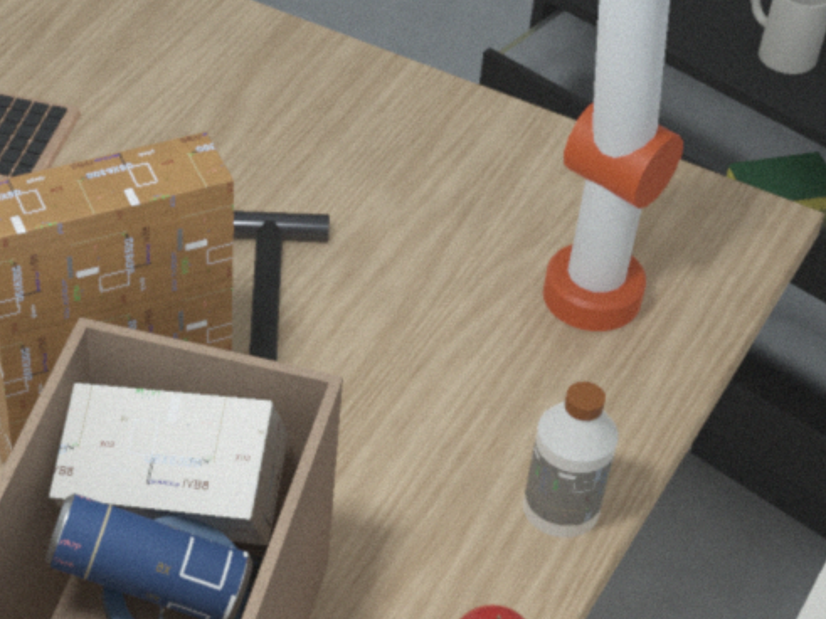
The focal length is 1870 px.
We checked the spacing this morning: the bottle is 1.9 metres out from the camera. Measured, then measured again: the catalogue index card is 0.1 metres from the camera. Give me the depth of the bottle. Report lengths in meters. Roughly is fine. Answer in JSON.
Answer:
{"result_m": 1.9}
